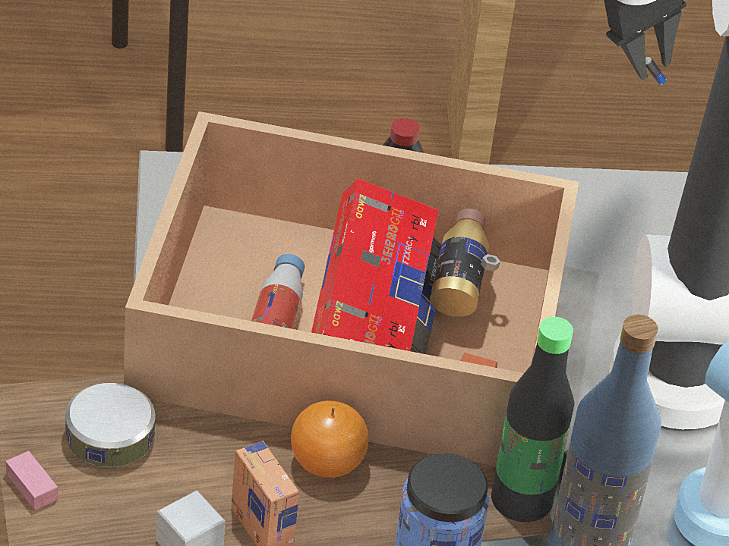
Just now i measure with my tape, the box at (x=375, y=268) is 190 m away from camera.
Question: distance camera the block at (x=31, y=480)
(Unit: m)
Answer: 2.18 m.

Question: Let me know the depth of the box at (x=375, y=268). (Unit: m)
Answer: It looks closer to 2.27 m, so I'd double-check that 190 m.

